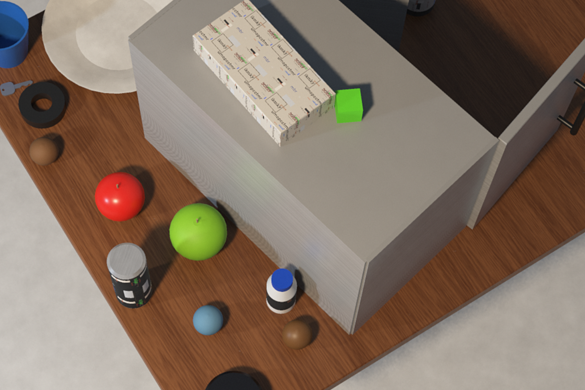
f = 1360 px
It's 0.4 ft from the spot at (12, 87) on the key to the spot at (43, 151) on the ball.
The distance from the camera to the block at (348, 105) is 4.8 ft.
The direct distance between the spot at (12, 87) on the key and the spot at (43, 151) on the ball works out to 0.4 ft.
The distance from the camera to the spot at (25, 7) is 8.4 ft.
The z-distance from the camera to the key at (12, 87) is 5.8 ft.
